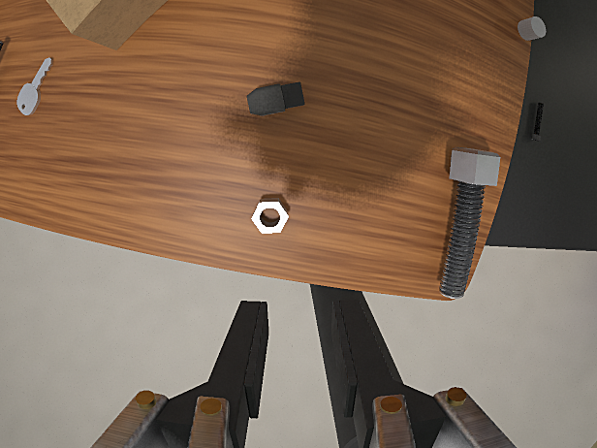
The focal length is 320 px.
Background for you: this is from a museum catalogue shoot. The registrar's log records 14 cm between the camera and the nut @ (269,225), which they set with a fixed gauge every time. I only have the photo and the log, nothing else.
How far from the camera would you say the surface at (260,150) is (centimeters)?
The camera is 13.4 cm from the surface at (260,150).
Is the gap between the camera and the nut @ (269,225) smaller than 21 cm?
Yes
